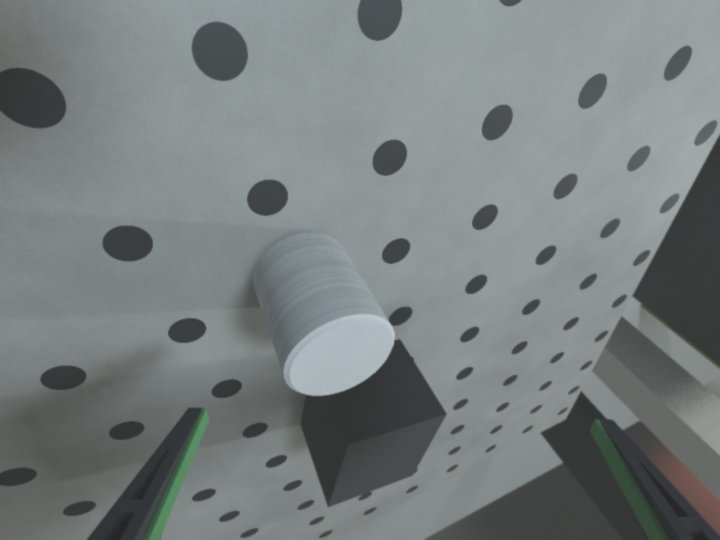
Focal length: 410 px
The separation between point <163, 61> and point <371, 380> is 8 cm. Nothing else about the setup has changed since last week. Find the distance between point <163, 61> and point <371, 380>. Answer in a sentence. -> Point <163, 61> and point <371, 380> are 8 cm apart.
